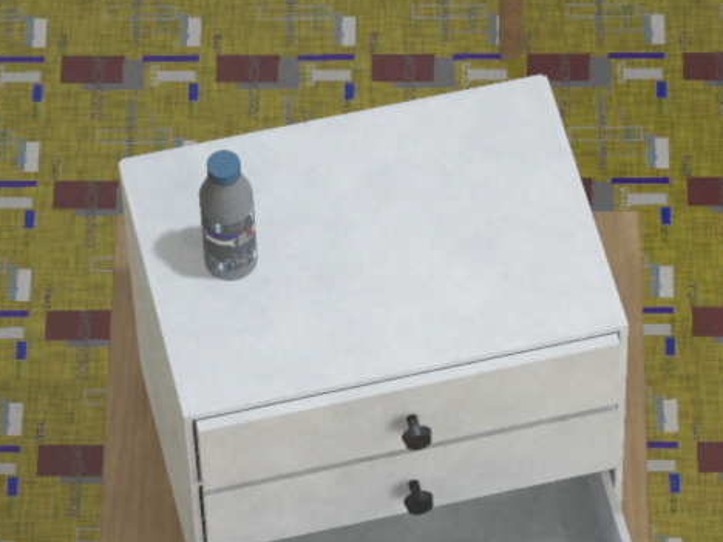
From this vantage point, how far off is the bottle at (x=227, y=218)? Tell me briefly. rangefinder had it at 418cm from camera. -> Measured from the camera, the bottle at (x=227, y=218) is 418cm away.
